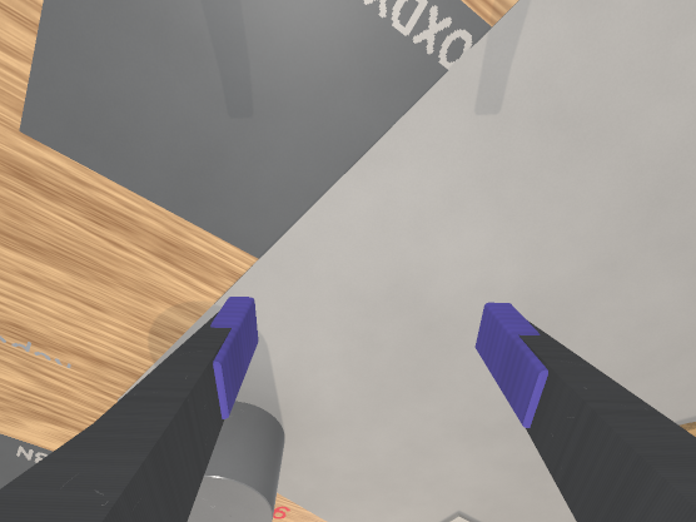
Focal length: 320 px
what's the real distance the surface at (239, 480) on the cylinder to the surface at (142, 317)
0.091 meters

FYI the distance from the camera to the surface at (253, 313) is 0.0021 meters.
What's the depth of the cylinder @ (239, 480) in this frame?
0.146 meters

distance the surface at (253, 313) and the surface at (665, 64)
0.169 meters

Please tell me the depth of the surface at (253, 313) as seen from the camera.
I think there's been a mix-up: it looks like 0.105 meters, not 0.0021 meters.

